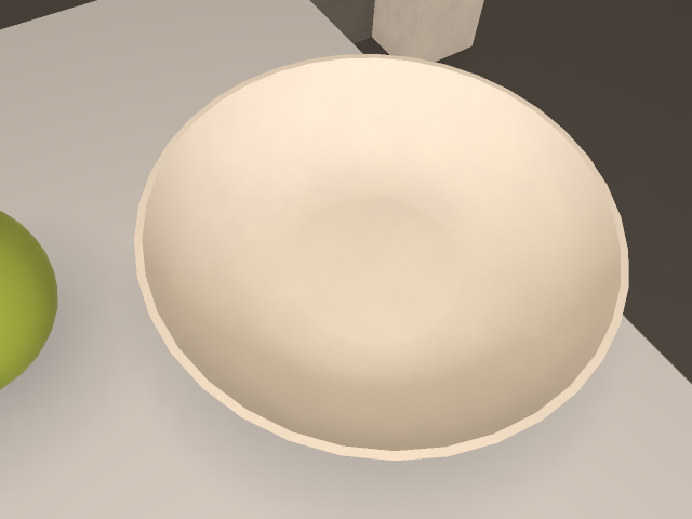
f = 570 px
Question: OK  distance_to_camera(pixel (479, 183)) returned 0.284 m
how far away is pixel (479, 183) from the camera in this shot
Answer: 0.284 m

